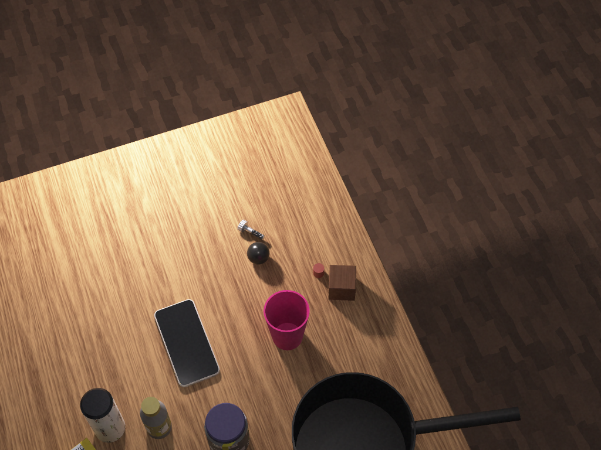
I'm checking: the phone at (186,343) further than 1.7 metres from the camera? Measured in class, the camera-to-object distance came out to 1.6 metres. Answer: nope
